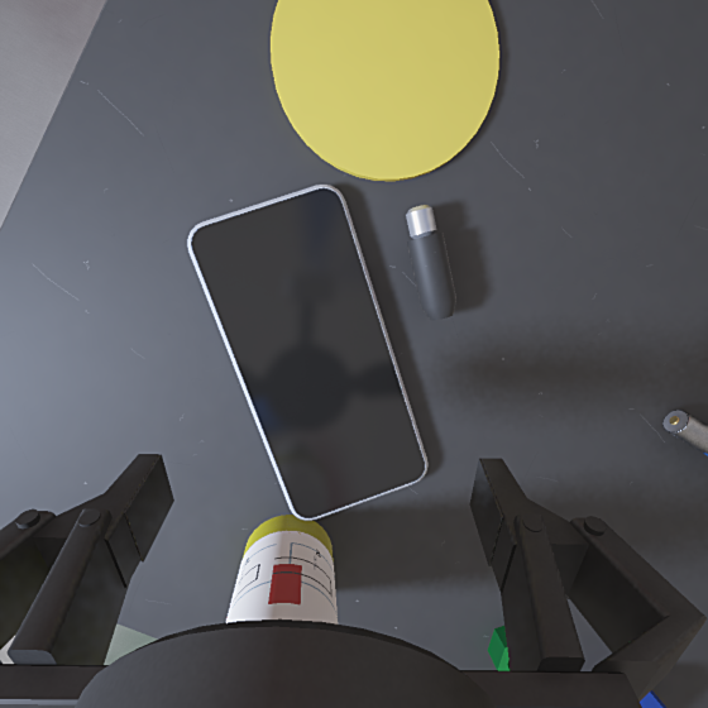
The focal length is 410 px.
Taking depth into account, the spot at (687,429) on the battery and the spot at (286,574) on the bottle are 21.9 cm apart.
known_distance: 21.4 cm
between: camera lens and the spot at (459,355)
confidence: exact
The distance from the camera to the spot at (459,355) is 21.4 cm.
